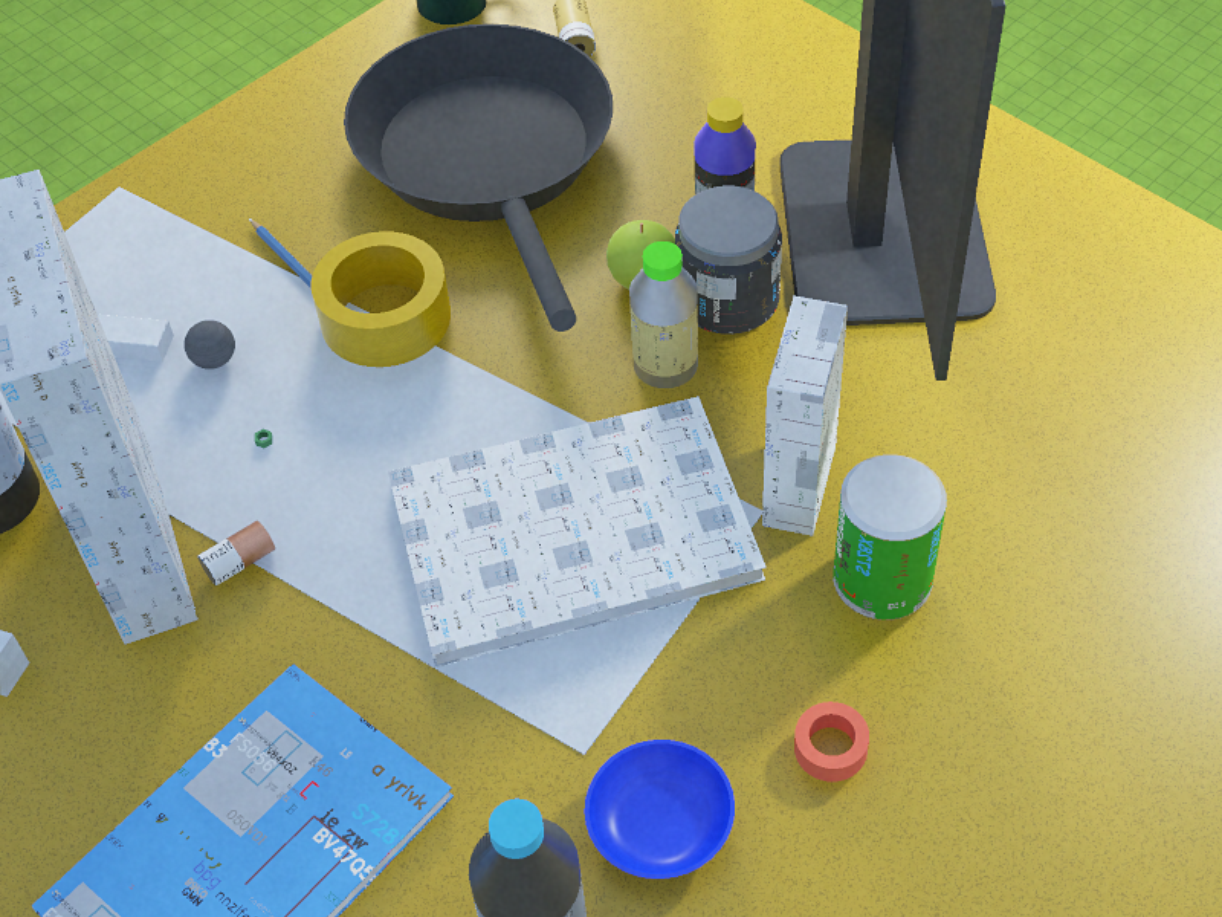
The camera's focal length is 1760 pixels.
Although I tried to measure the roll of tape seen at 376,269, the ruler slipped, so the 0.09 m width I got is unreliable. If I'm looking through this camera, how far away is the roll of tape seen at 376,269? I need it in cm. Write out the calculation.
Physical size ≈ 10.3 cm
Endpoints: (319, 315), (445, 283)
Size in the image = √((445 − 319)² + (315 − 283)²) = 130 px
Depth = focal length × physical size ÷ size in the image = 1760 × 10.3 ÷ 130 = 139.4 cm
